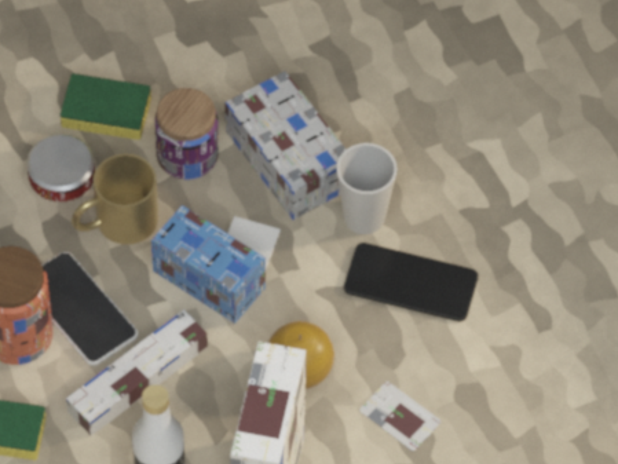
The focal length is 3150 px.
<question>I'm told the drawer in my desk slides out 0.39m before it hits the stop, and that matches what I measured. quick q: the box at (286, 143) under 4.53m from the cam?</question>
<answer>Yes.</answer>
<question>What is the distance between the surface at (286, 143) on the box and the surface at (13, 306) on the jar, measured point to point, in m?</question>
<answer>Roughly 0.43m.</answer>
